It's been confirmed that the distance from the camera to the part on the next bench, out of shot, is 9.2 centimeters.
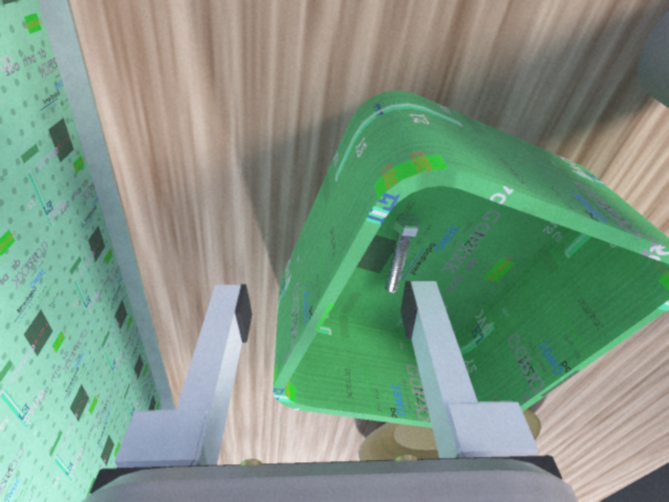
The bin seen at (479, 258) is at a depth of 23 centimeters.
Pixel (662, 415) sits 41 centimeters from the camera.
